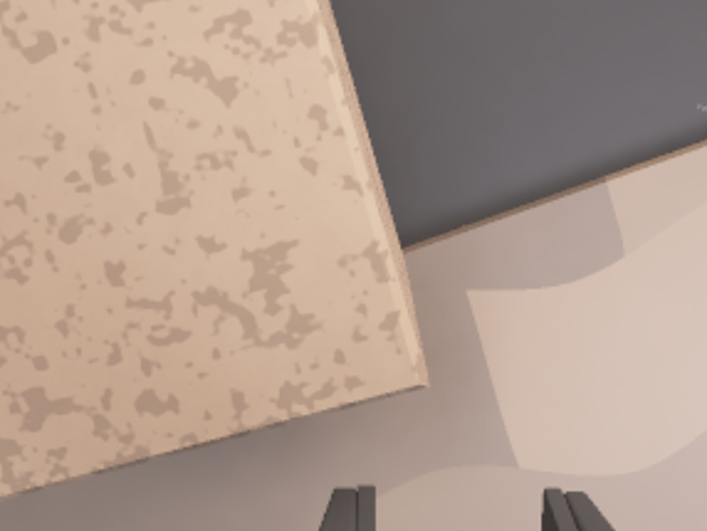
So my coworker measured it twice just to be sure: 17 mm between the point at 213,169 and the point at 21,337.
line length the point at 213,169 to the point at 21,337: 17 mm
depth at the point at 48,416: 65 mm
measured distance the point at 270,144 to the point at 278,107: 2 mm
